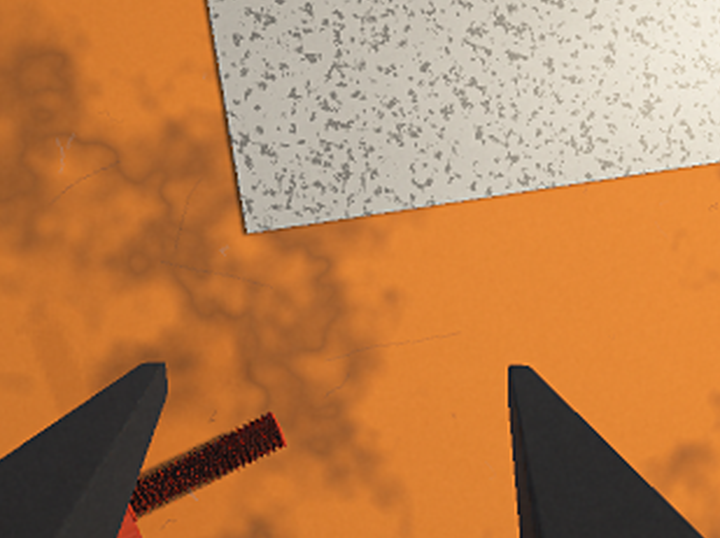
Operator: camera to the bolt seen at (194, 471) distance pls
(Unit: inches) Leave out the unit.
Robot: 8
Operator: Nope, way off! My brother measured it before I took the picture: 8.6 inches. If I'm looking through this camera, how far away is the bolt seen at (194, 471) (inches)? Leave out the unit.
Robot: 8.6
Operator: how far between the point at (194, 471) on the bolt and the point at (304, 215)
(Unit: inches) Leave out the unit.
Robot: 2.4
